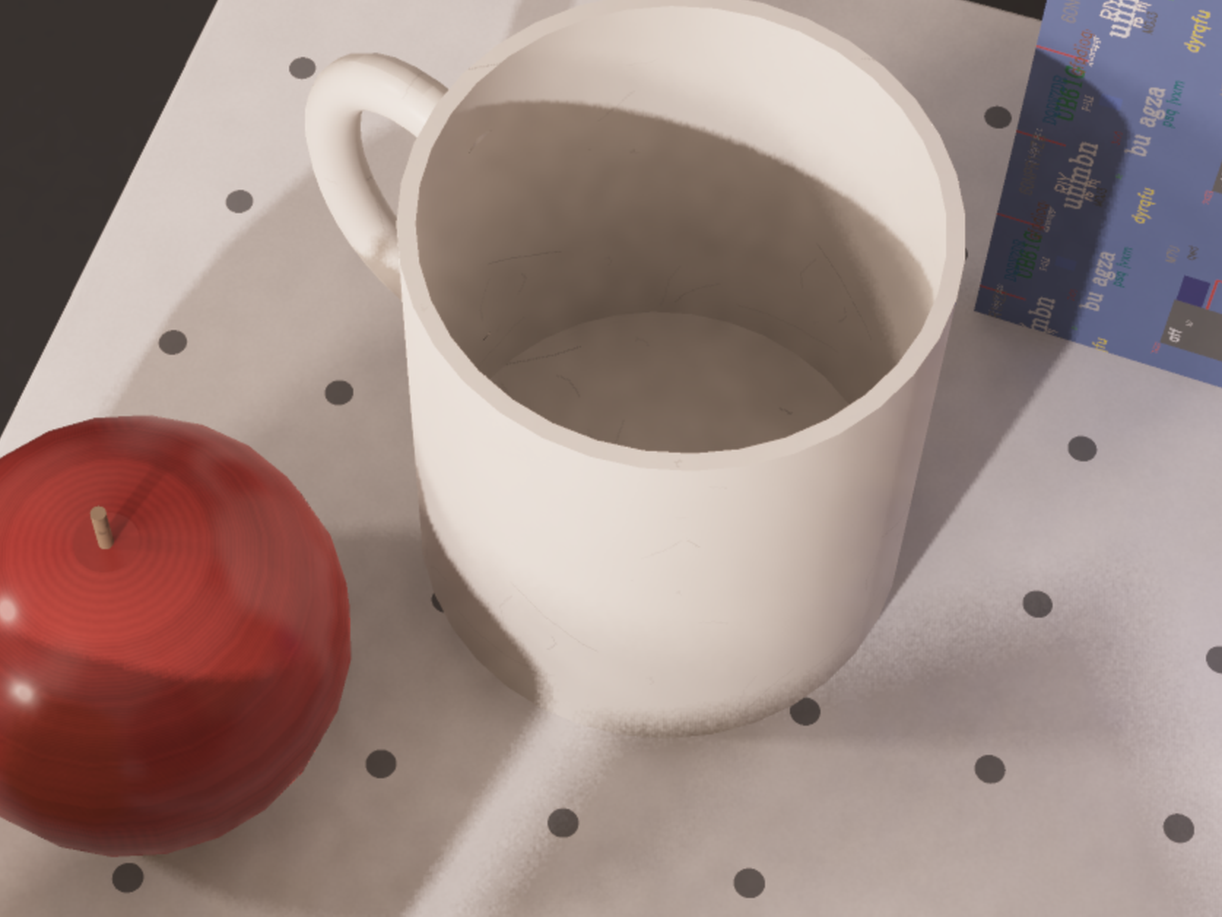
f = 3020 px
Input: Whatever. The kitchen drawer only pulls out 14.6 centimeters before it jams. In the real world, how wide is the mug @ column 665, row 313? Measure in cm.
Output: Around 9.4 cm
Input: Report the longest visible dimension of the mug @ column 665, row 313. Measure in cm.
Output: Around 13.3 cm
